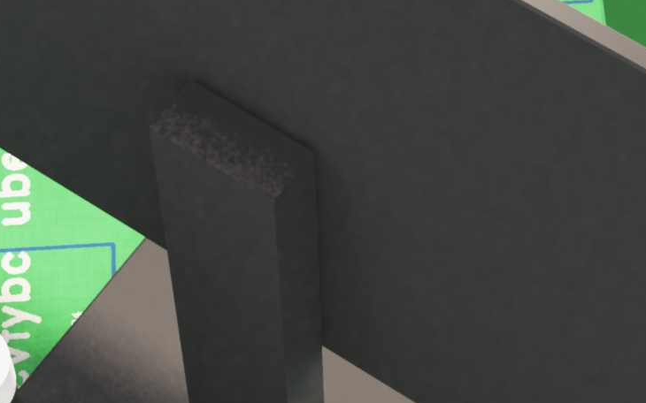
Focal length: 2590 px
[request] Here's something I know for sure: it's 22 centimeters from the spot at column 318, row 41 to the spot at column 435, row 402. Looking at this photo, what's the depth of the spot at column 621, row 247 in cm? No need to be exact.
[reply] 83 centimeters
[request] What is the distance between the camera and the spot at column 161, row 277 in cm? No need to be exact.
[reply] 119 centimeters
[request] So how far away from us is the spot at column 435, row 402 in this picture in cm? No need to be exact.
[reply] 102 centimeters
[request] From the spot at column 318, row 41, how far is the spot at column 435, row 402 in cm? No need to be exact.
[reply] 22 centimeters
